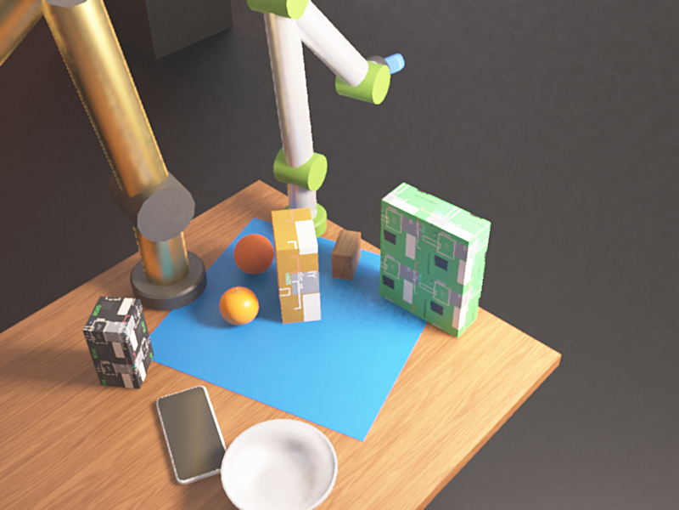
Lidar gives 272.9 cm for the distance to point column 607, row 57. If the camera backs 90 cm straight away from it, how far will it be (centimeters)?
Going by the figure you gave, it's 362.9 cm.
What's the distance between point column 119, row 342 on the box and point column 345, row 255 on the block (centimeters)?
Straight line: 34.1 cm.
